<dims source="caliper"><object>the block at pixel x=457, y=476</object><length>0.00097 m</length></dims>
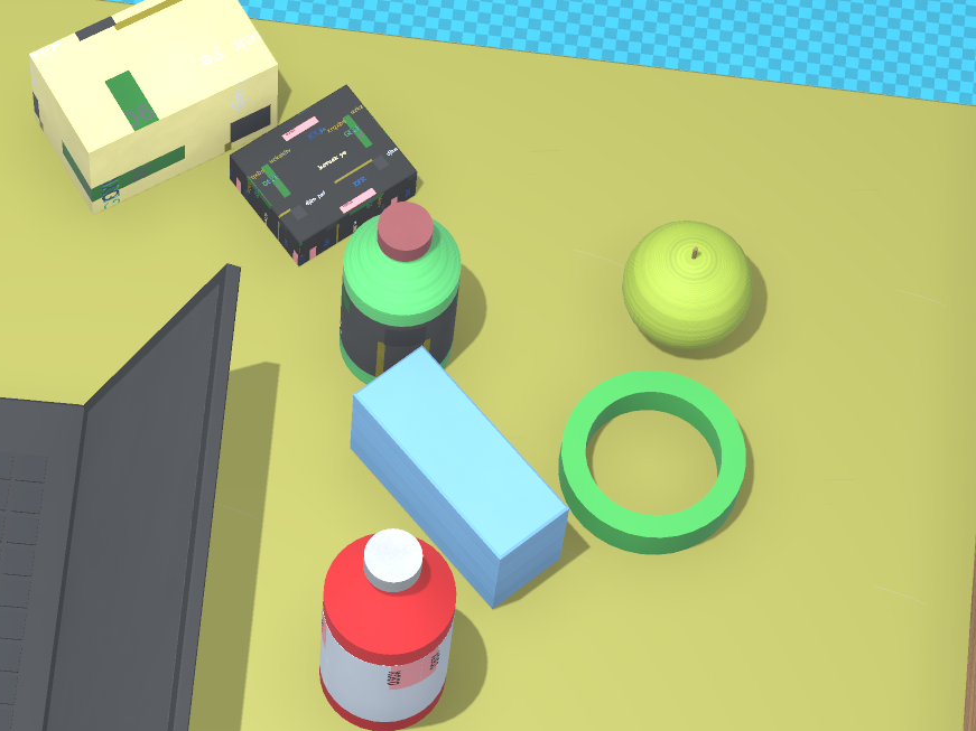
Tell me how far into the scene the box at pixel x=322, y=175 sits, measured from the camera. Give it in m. 2.22 m
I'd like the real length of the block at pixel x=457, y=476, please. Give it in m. It looks closer to 0.14 m, so I'd double-check that 0.00097 m.
